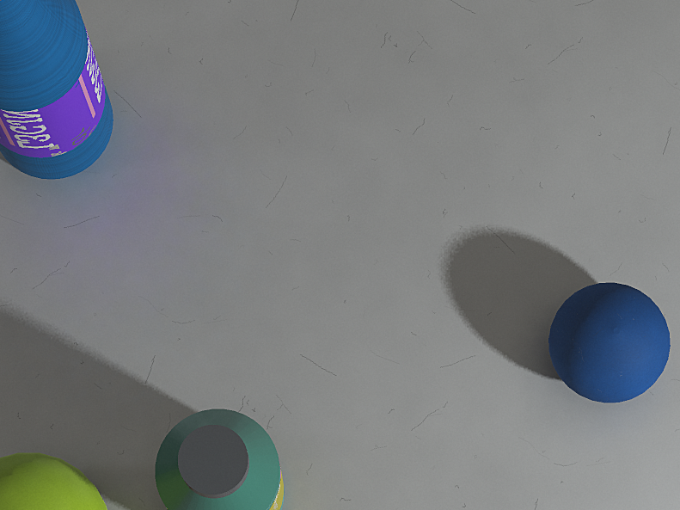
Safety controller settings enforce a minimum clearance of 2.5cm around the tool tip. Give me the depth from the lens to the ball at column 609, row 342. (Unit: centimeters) Estimated at 101.4cm.
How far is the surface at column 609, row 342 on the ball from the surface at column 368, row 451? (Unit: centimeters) Just about 13cm.
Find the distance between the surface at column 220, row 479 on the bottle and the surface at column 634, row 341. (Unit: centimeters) ~20.9cm
